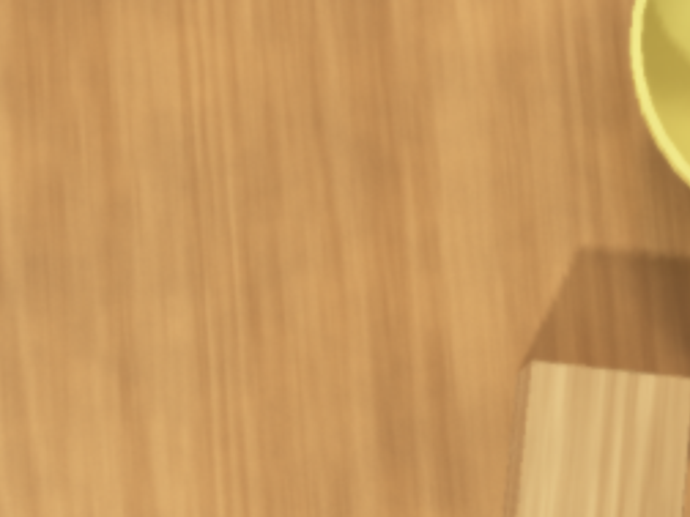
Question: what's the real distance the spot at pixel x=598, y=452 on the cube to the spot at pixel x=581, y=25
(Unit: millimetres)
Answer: 149mm

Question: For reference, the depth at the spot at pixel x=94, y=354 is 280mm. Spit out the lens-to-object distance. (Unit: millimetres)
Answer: 280mm

